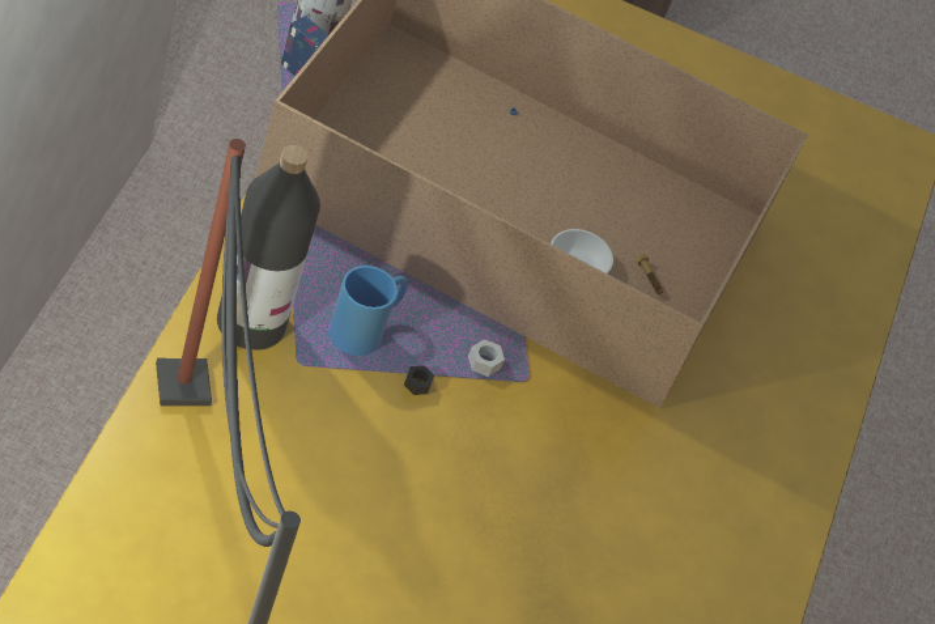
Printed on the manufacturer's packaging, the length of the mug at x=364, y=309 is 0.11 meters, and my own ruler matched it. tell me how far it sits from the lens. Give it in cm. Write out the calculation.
Real size = 11.0 cm (as stated)
Edges: (352, 353), (380, 269)
Apparent size = √((380 − 352)² + (353 − 269)²) = 89 px
Focal length ≈ 2170 px
Distance = focal length × real size ÷ apparent size = 2170 × 11.0 ÷ 89 = 268.2 cm
